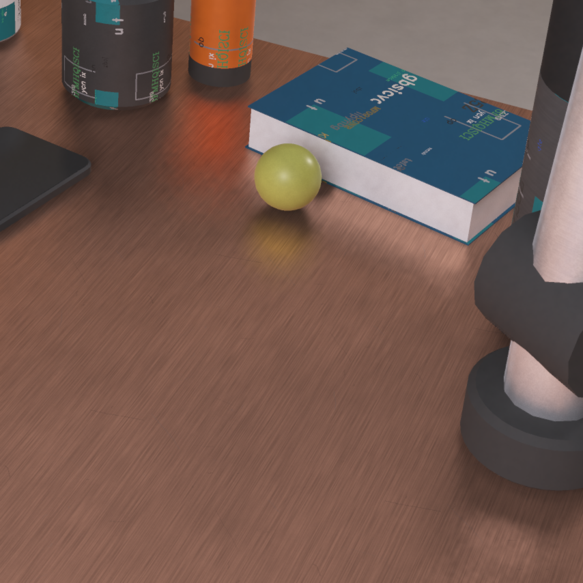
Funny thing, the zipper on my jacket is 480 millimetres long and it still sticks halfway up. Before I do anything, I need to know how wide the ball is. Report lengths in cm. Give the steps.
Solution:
Distance ≈ 101.7 cm
Edges: (254, 177), (321, 177)
Size in the image = 321 - 254 = 67 px
Focal length ≈ 1610 px
Physical size = distance * size in the image / focal length = 101.7 * 67 / 1610 = 4.2 cm
